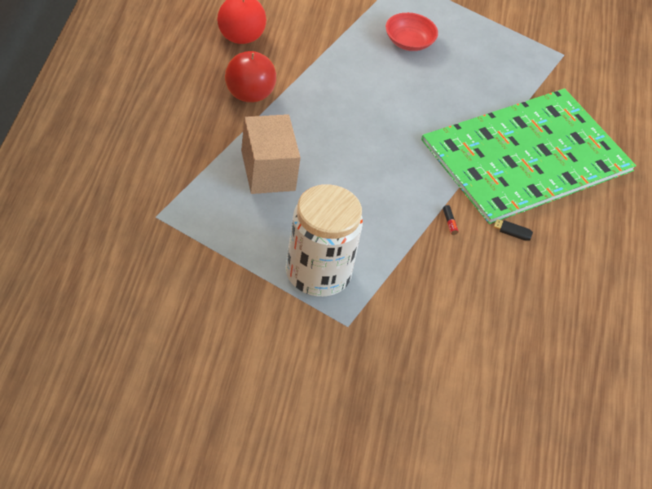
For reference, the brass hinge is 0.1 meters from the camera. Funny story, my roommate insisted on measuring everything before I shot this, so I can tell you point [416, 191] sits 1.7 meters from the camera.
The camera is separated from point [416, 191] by 1.7 meters.
